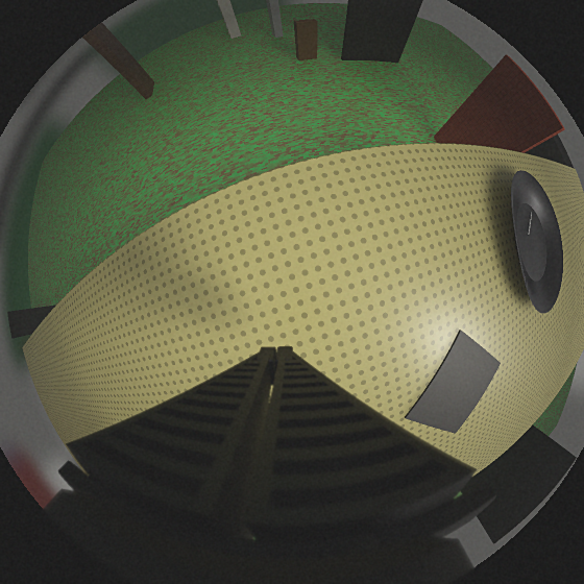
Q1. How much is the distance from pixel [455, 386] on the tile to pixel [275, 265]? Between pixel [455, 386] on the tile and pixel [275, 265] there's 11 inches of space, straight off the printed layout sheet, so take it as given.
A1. 11 inches.

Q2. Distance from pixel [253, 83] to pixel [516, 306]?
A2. Approximately 99 inches.

